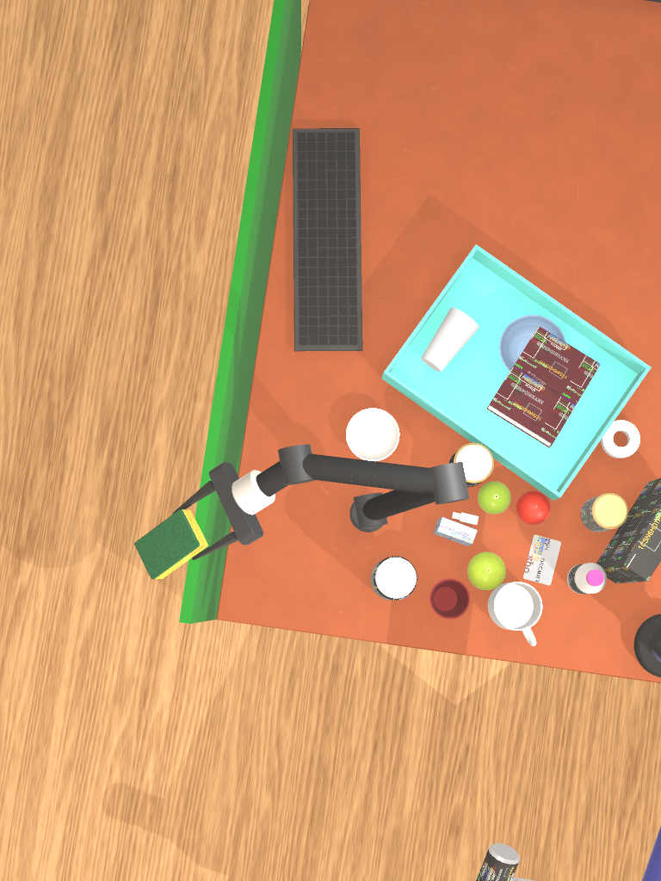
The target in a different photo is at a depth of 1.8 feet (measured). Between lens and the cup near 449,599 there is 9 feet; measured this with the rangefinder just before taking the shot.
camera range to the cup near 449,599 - 9 feet
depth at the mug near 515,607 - 9 feet
